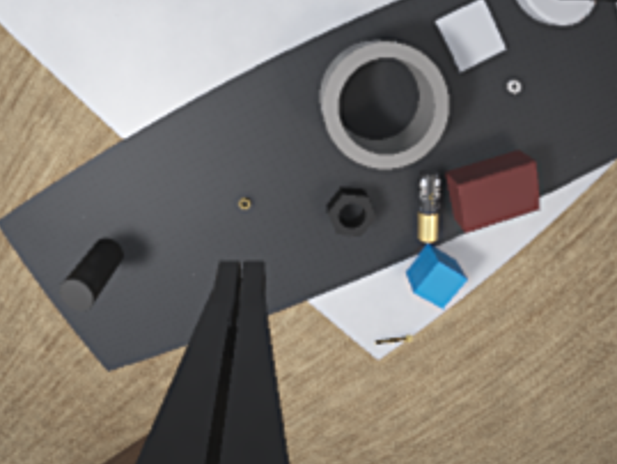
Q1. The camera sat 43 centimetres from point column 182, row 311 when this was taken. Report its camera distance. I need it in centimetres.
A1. 43 cm

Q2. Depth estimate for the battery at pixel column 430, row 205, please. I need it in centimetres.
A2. ~36.8 cm

